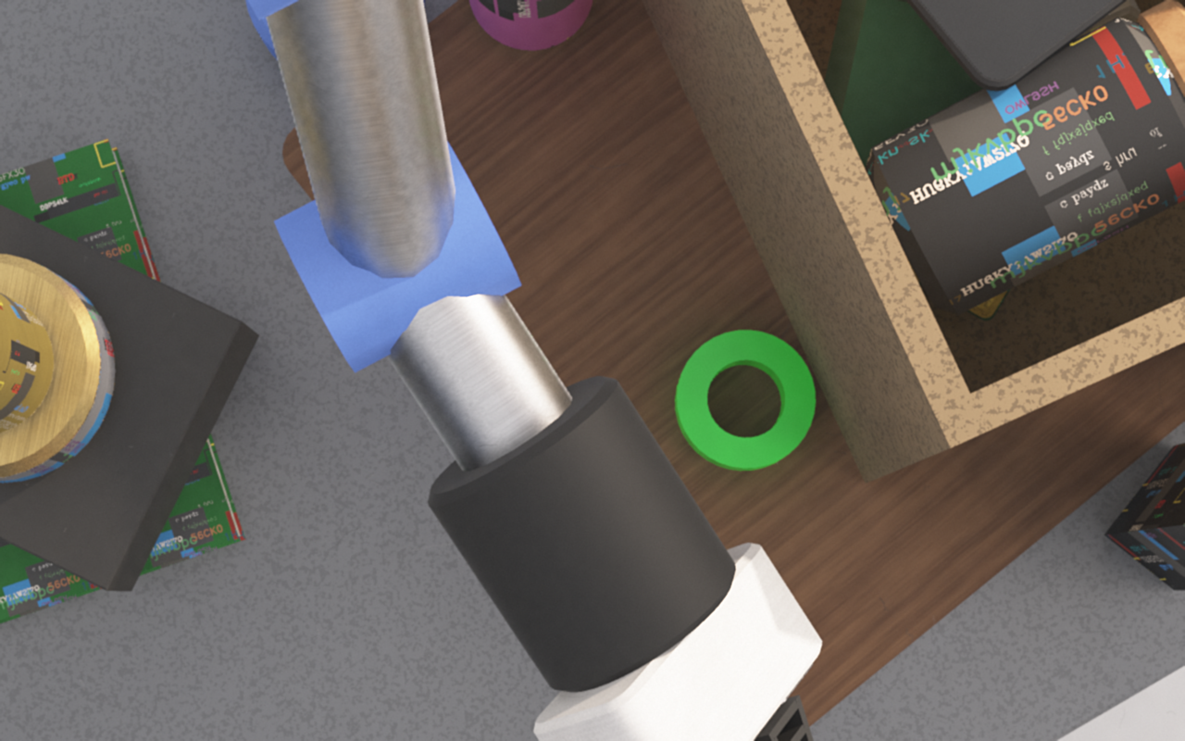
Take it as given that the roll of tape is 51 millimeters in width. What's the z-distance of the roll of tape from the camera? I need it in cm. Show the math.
Real size ≈ 5.1 cm (your figure)
Edge pixels: (695, 449), (794, 350)
Size in pixels = √((794 − 695)² + (449 − 350)²) = 140 px
Focal length ≈ 2230 px
Distance = focal length × real size / size in pixels = 2230 × 5.1 / 140 = 81.2 cm
